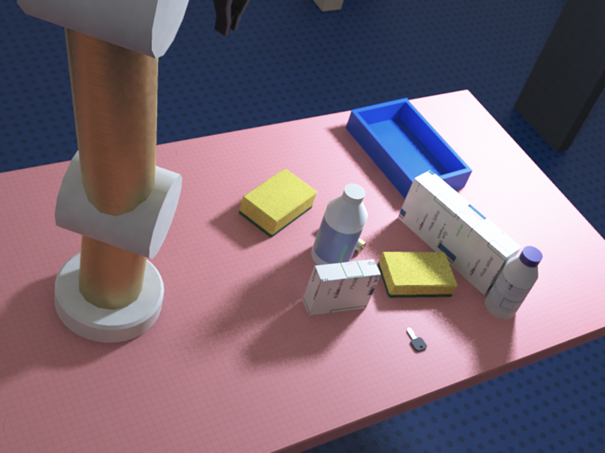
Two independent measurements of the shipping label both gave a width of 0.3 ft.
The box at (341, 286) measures 0.3 ft across.
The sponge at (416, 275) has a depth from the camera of 4.3 ft.
